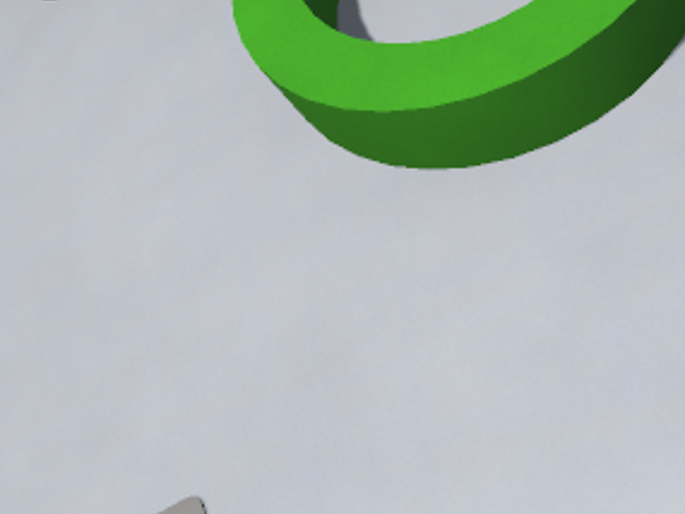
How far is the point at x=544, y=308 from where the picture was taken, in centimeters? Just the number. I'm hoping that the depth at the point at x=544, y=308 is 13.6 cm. 18.6
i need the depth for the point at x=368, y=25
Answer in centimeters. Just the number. 23.7
